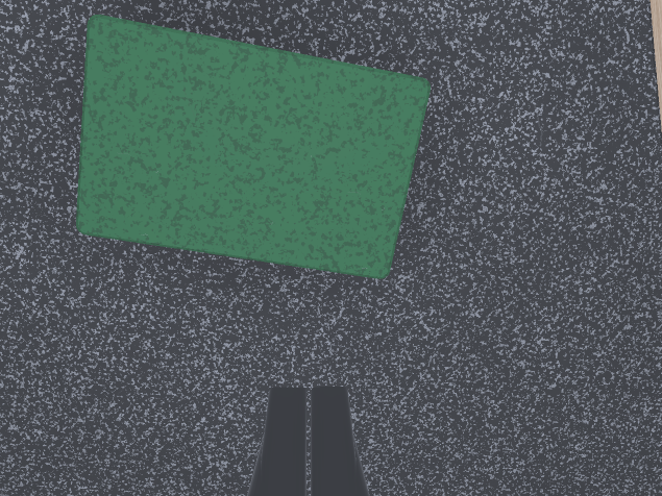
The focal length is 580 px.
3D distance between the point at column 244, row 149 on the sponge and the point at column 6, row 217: 10.2cm
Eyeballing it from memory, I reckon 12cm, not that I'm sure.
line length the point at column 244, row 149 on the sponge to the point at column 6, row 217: 10.2cm
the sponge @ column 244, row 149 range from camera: 18.1cm
